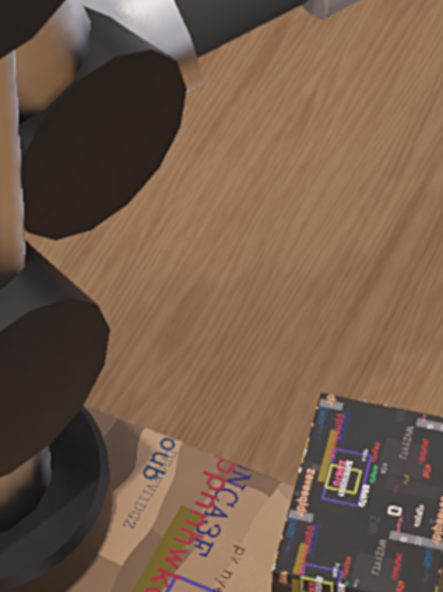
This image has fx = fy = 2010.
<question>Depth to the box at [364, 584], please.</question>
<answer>76.8 cm</answer>
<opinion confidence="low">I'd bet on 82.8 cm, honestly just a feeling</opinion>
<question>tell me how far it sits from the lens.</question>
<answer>76.8 cm</answer>
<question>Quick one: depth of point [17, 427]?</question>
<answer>85.1 cm</answer>
